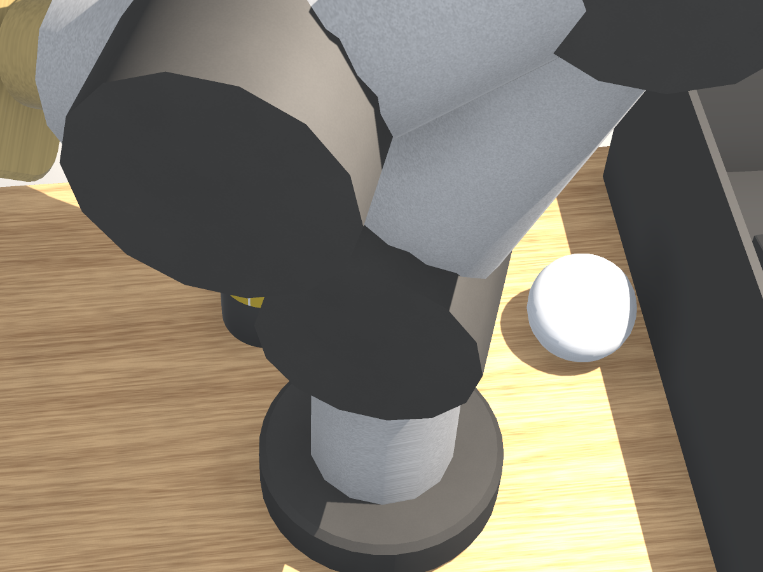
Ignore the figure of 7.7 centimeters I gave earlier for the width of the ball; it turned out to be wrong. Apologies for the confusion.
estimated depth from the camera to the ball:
82.8 centimeters.
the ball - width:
6.5 centimeters.
